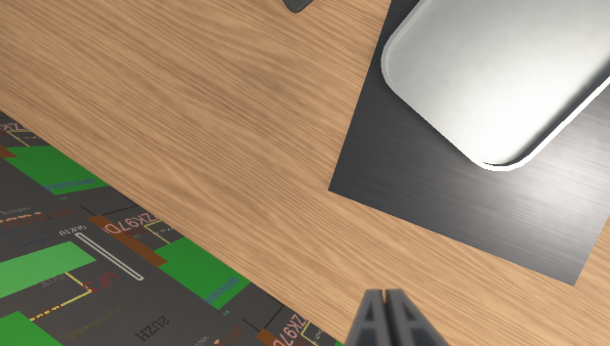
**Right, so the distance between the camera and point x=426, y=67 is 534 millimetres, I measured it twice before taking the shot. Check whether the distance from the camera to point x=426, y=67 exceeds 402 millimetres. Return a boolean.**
True

